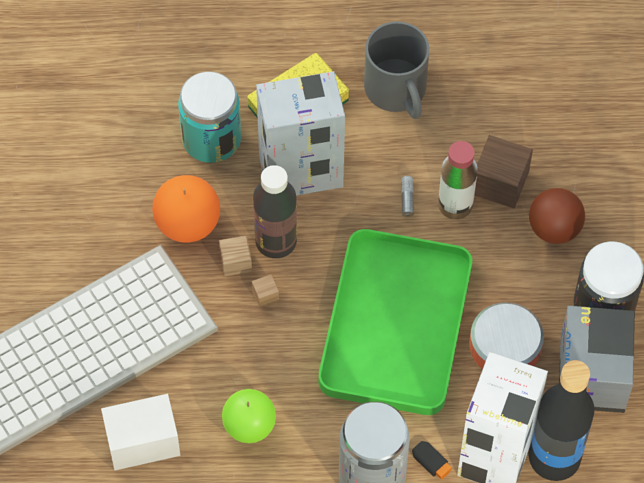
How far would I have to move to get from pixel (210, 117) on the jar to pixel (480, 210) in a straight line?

approx 0.35m

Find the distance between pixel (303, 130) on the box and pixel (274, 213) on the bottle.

Roughly 0.1m.

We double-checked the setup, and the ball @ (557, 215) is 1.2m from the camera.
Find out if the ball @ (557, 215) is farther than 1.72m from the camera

no

